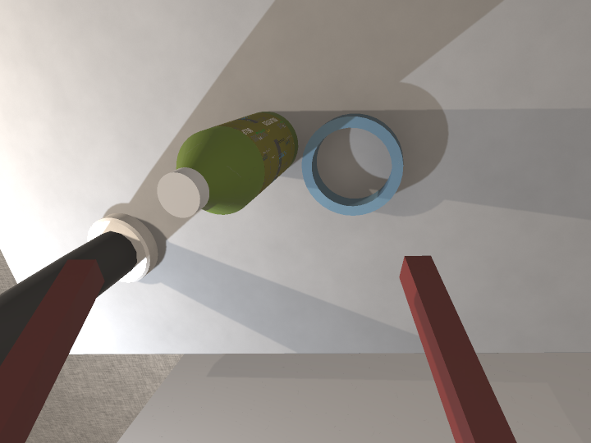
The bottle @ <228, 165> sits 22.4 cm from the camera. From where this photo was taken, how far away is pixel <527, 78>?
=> That's 27.3 cm.
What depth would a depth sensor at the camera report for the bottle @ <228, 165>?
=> That's 22.4 cm.
